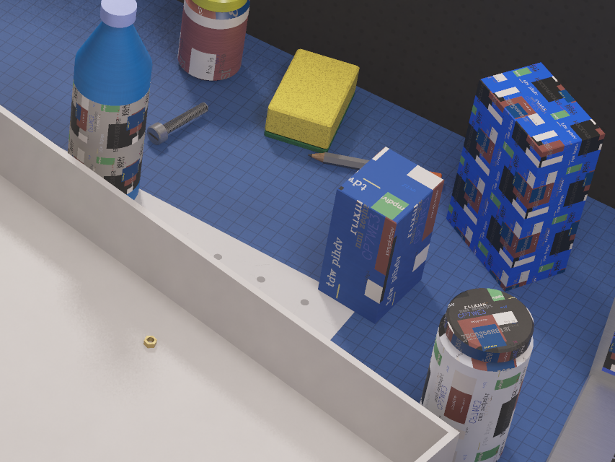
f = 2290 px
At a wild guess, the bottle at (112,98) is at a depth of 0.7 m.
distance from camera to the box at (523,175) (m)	1.9
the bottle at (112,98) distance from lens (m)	1.9
